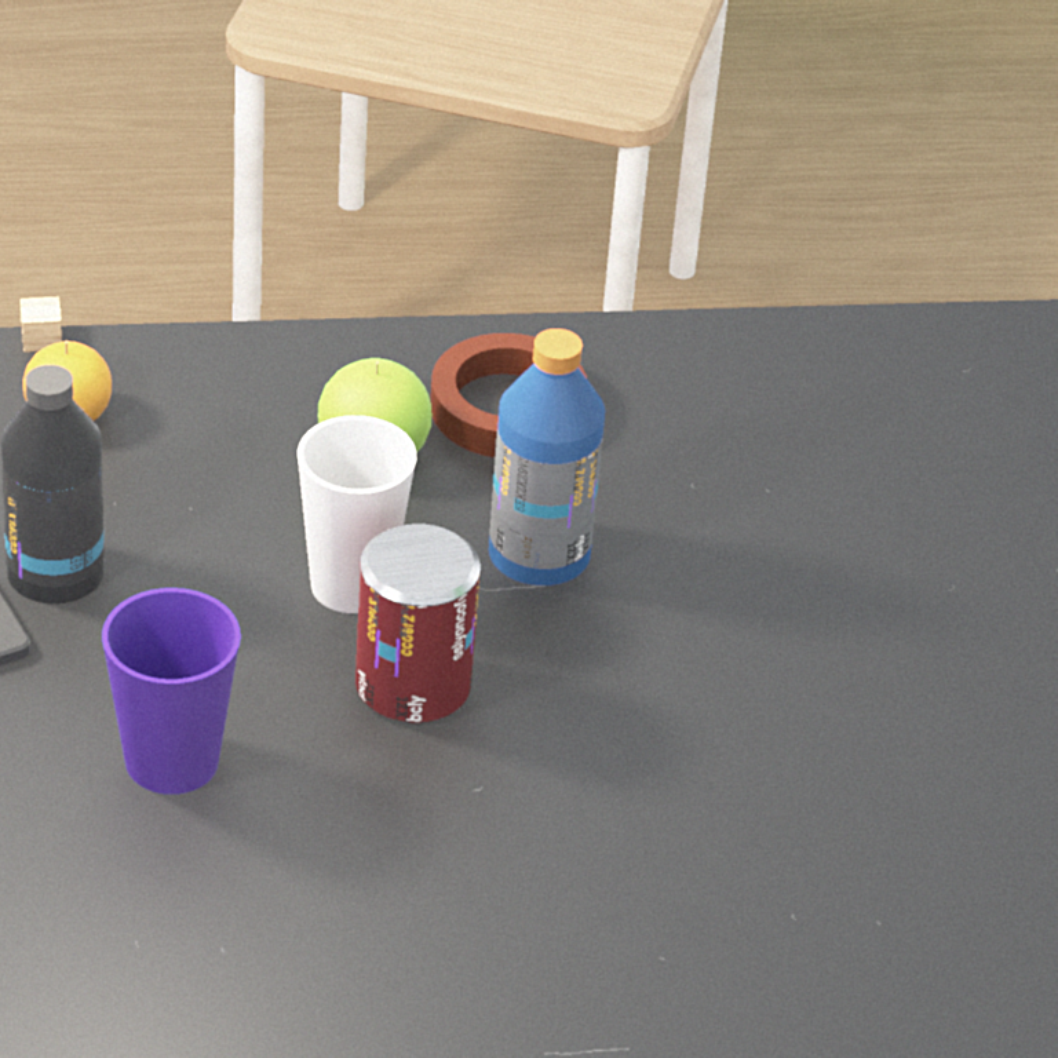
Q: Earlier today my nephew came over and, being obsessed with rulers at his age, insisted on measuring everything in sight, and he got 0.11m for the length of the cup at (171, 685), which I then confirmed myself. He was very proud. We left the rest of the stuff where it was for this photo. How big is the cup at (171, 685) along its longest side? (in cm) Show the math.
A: Actual size = 11.0 cm (your figure)
There's nothing to calculate: the length is 11.0 cm.
